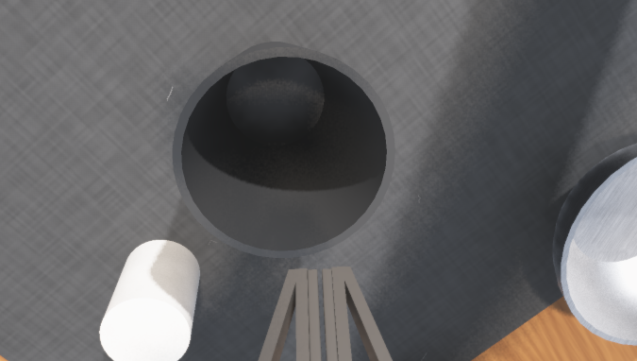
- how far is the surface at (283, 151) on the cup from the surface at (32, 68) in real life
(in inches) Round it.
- around 5 inches
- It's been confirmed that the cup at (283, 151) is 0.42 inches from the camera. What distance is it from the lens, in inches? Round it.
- Roughly 11 inches. The 0.42 inches figure must have the wrong number or unit.
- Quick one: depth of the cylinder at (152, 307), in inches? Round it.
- around 10 inches
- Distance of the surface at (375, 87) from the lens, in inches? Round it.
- around 11 inches
